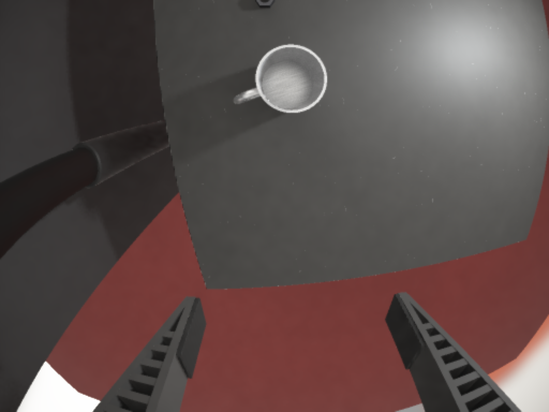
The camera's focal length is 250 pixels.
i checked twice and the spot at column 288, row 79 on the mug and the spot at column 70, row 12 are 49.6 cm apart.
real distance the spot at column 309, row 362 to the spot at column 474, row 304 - 126.1 cm
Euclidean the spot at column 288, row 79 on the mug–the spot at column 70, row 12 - 49.6 cm
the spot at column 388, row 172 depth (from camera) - 30.4 cm
